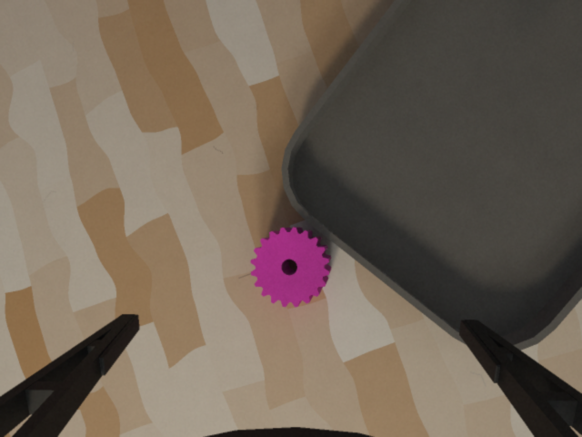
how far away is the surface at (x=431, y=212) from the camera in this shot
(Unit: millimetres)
199 millimetres
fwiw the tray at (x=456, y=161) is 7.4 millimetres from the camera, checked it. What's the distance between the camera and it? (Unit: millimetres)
Roughly 198 millimetres. The 7.4 millimetres figure must have the wrong number or unit.
